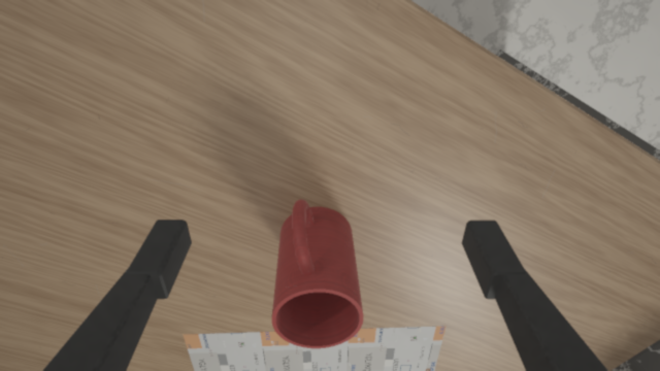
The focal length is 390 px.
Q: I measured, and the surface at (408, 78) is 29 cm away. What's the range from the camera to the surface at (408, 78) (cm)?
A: 29 centimetres
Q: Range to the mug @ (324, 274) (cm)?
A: 28.2 centimetres
